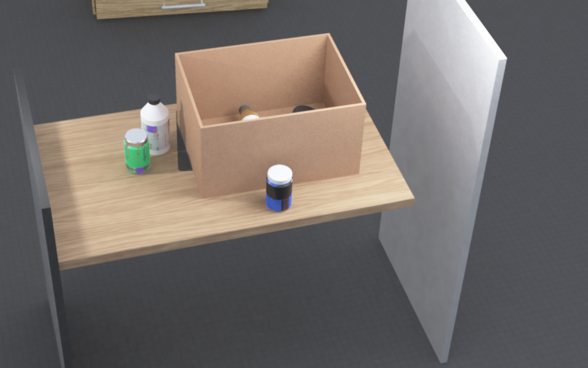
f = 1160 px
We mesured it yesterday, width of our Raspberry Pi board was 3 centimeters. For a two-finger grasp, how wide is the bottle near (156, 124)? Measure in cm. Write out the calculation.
Distance from the camera ≈ 287.2 cm
Endpoints: (141, 124), (169, 123)
Size in the image = √((169 - 141)² + (124 - 123)²) = 28 px
Physical size = distance from the camera × size in the image / focal length = 287.2 × 28 / 1160 = 6.9 cm
